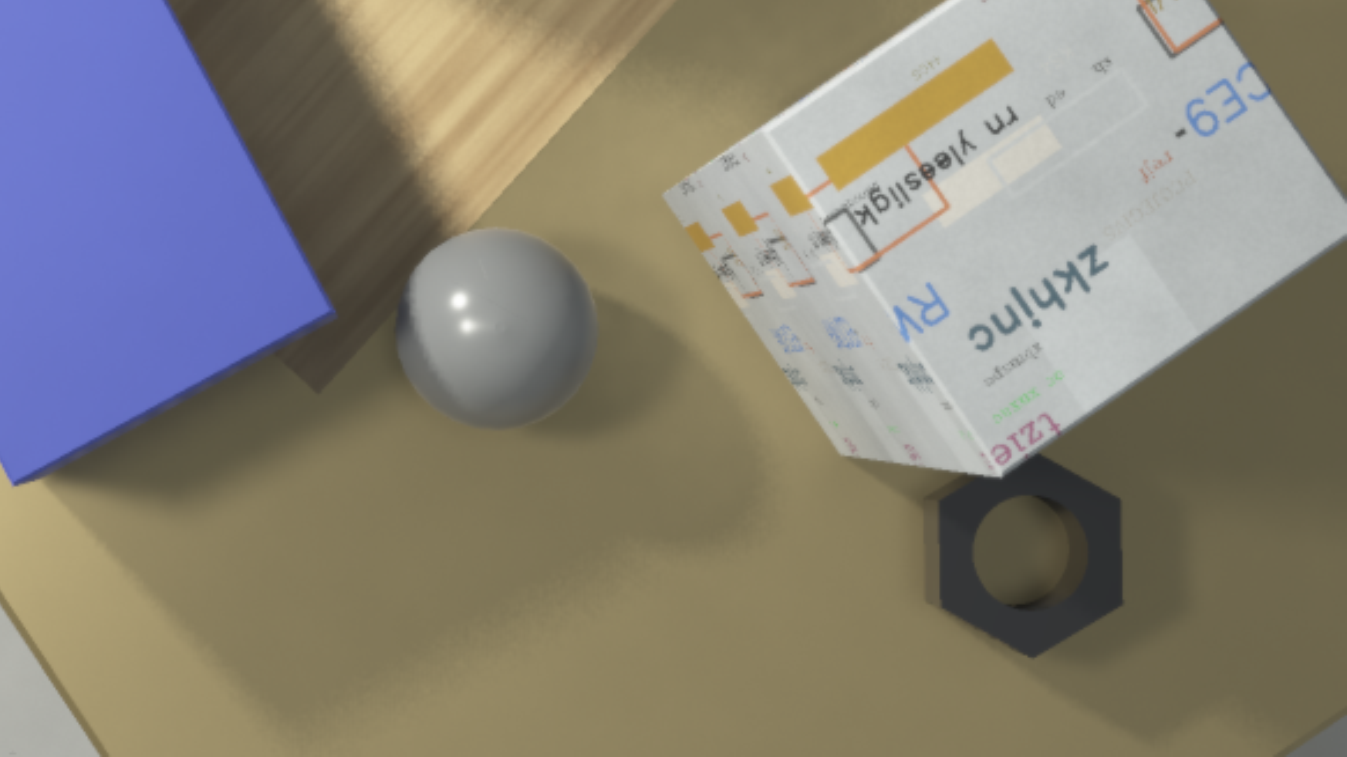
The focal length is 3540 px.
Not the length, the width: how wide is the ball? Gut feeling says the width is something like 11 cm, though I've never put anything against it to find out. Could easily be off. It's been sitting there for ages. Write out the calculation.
Distance ≈ 73.5 cm
Edge pixels: (425, 257), (567, 399)
Size in the image = √((567 - 425)² + (399 - 257)²) = 201 px
Actual size = distance × size in the image / focal length = 73.5 × 201 / 3540 = 4.2 cm
